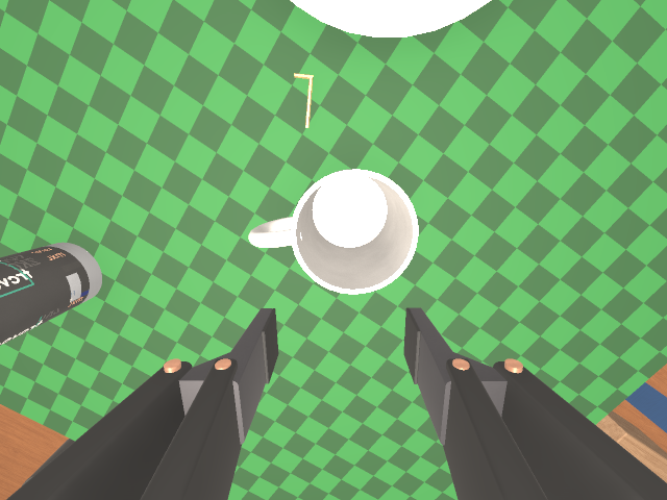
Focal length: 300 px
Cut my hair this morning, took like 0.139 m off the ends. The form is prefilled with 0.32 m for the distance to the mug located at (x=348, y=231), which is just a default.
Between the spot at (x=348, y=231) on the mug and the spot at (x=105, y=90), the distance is 0.229 m.
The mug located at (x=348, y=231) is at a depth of 0.261 m.
